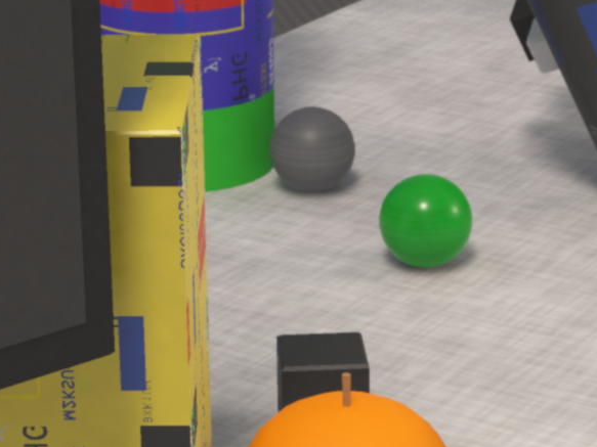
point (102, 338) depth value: 600mm
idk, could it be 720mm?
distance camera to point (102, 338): 600mm
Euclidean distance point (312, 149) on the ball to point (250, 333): 156mm
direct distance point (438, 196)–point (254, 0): 156mm
